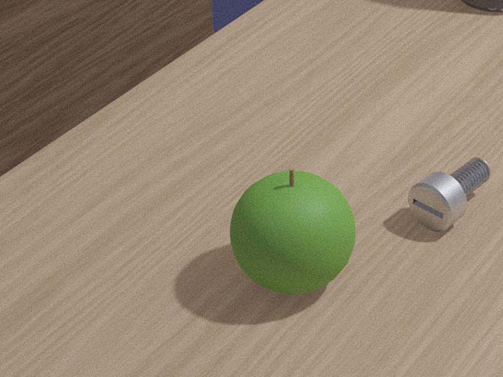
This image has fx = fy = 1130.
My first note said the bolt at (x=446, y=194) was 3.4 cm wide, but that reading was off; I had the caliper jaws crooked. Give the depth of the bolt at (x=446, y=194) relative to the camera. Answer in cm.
Measured from the camera, the bolt at (x=446, y=194) is 61.3 cm away.
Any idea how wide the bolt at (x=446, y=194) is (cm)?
The bolt at (x=446, y=194) has a width of 2.7 cm.
